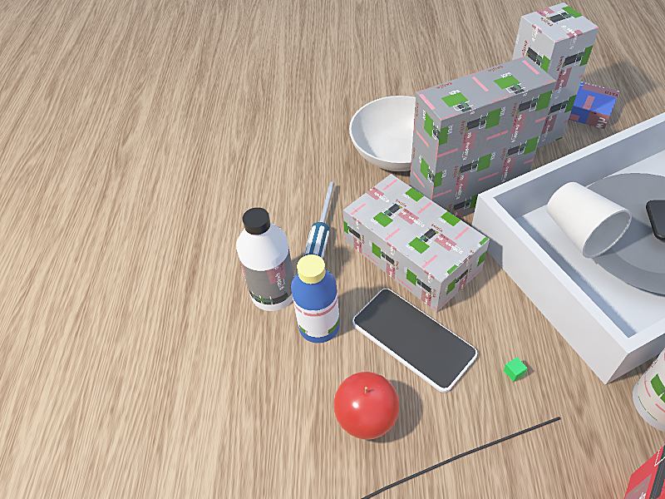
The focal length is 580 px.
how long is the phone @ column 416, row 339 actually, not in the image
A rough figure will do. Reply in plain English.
Somewhere around 0.14 meters.
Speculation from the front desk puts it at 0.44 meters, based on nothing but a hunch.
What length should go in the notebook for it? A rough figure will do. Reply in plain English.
Estimated 0.14 meters.
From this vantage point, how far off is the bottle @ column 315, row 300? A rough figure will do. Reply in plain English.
It's roughly 0.64 meters from the lens.
